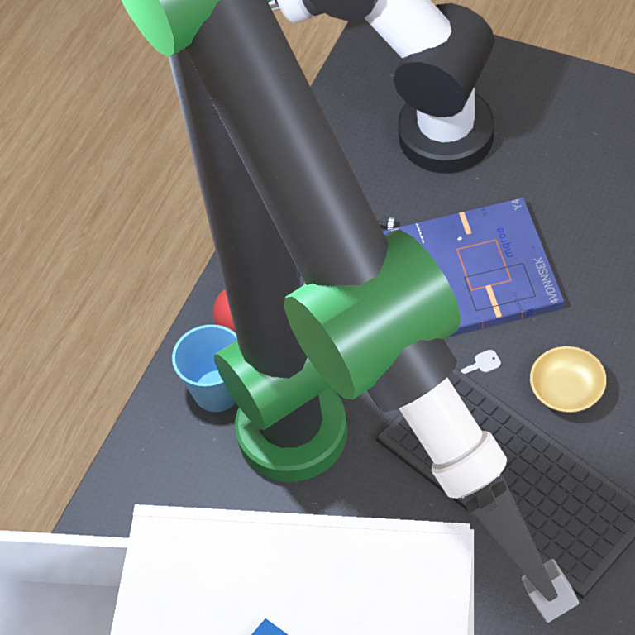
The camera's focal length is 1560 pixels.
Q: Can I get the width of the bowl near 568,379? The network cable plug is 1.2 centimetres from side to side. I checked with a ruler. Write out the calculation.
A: Depth ≈ 181.8 cm
Edges: (530, 379), (605, 379)
Span in pixels = 605 − 530 = 75 px
True span = depth × span in pixels / focal length = 181.8 × 75 / 1560 = 8.7 cm
